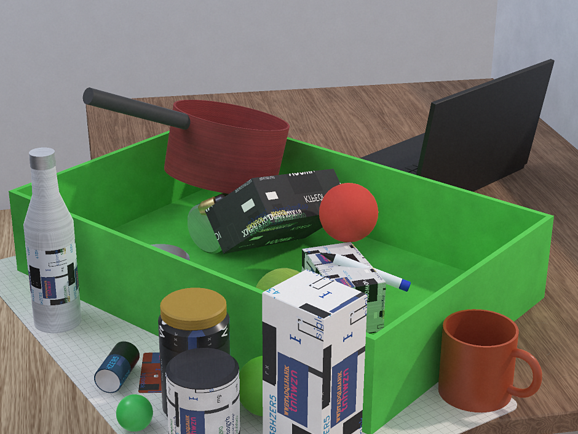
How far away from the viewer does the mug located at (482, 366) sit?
1208 millimetres
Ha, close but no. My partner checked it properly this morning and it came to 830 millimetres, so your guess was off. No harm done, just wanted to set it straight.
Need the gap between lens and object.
830 millimetres
